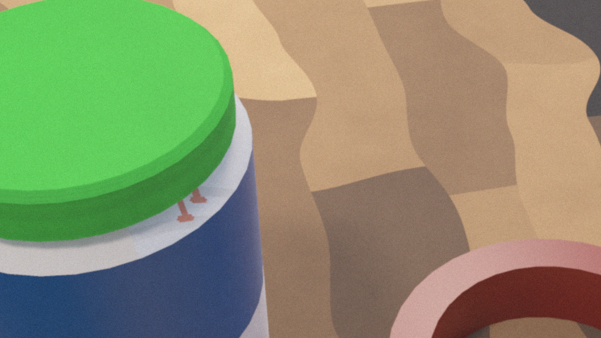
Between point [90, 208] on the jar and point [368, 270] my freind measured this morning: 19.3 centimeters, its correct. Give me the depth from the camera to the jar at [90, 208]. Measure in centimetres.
27.8 centimeters
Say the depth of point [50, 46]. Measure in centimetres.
32.2 centimeters
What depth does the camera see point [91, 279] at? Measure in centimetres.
28.9 centimeters
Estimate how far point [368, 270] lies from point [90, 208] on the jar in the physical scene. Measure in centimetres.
19.3 centimeters
